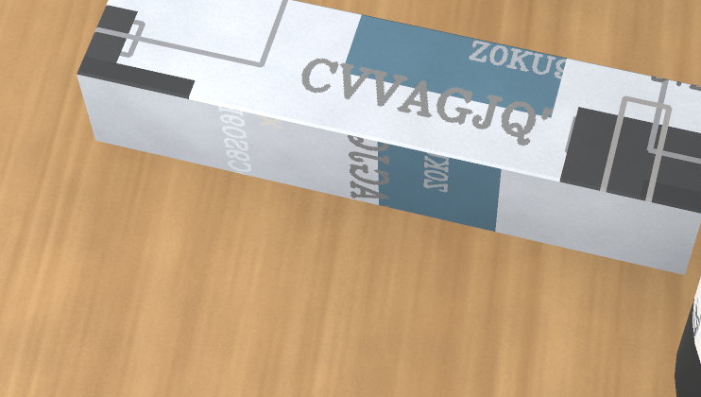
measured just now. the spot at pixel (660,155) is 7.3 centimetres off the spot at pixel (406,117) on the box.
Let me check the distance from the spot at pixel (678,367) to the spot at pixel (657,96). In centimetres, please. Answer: 7.8
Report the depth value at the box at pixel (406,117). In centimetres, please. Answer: 49.6
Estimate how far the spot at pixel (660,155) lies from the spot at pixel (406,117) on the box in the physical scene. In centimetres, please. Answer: 7.3
